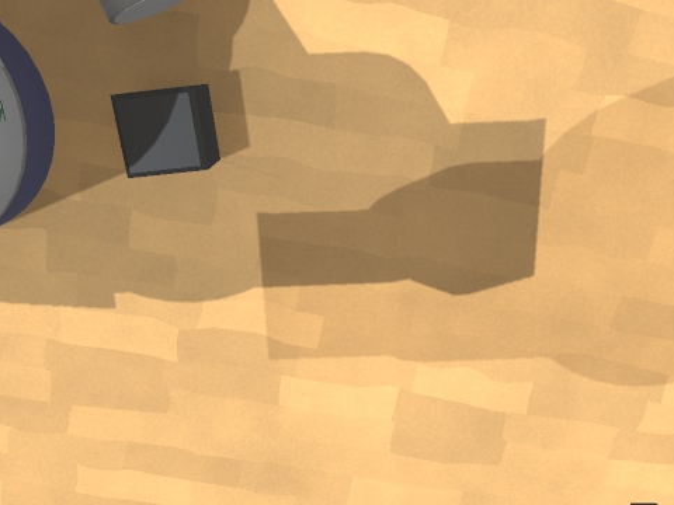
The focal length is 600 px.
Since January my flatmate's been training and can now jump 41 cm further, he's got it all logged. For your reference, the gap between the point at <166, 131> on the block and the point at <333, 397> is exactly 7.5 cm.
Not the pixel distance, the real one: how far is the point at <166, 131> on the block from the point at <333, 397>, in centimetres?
7.5 centimetres

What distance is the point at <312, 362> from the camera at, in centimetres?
The depth is 14.5 centimetres.

